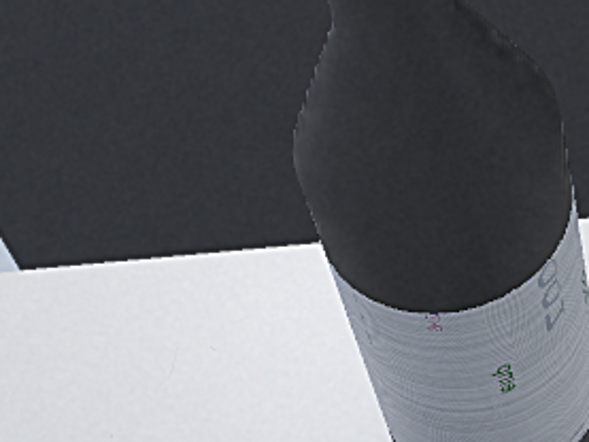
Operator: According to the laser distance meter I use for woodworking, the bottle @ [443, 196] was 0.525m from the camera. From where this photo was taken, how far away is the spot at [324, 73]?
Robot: The camera is 0.526m from the spot at [324, 73].
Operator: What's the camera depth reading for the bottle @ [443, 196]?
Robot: The camera is 0.525m from the bottle @ [443, 196].
